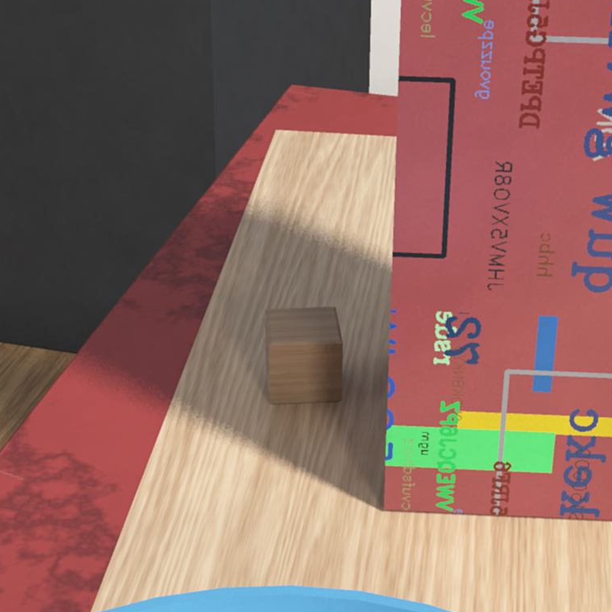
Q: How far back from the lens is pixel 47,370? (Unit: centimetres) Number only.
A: 173.3
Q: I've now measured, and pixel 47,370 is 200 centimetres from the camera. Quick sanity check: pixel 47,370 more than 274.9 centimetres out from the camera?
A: nope
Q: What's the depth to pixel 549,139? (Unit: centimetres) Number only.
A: 41.2
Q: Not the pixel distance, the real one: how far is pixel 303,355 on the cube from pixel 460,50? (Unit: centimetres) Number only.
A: 14.8
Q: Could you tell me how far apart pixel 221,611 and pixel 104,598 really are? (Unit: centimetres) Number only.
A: 7.6
